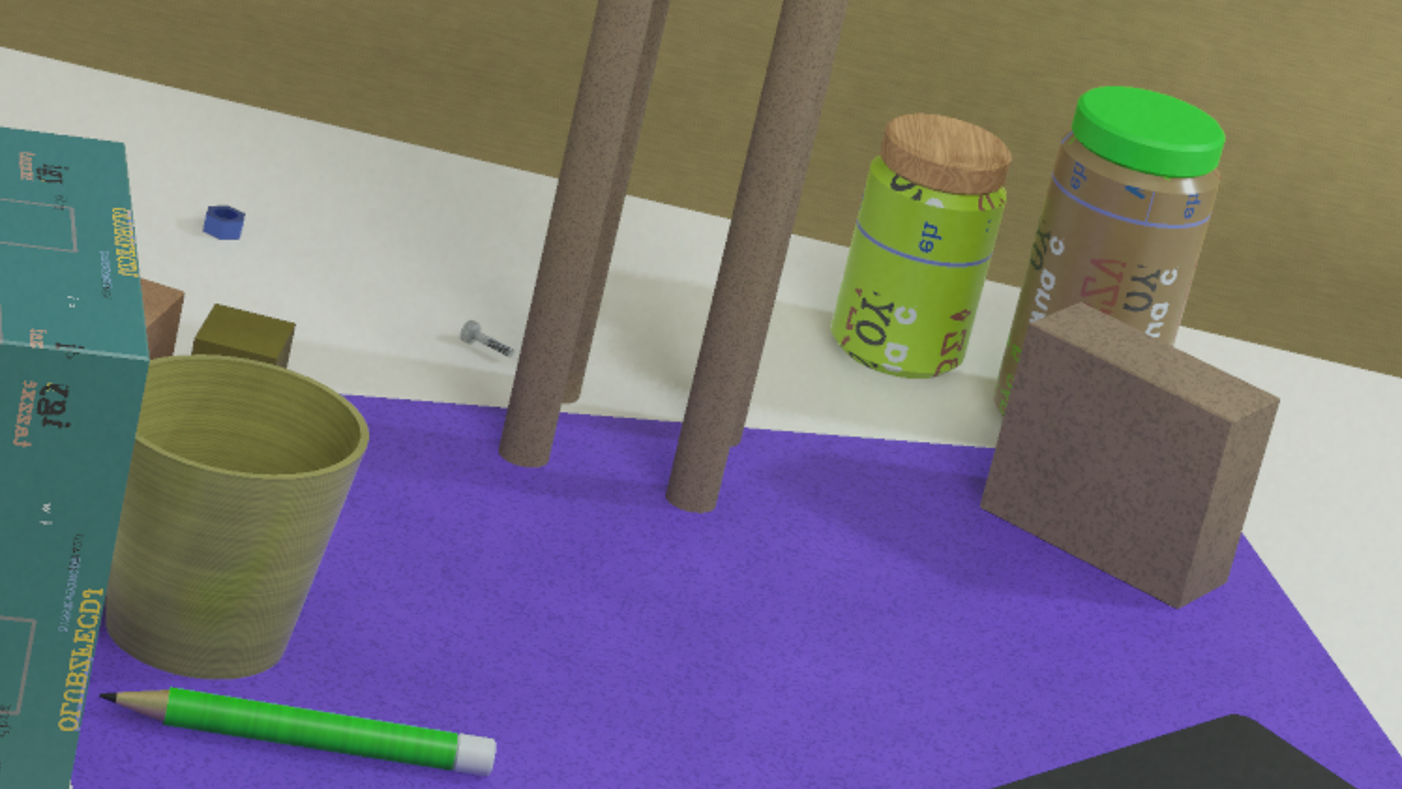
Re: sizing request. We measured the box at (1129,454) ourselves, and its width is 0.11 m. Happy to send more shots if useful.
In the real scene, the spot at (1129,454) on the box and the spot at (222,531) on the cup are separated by 0.42 m, point to point.
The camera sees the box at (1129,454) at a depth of 1.75 m.
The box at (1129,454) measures 0.11 m across.
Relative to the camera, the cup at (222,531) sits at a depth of 1.49 m.
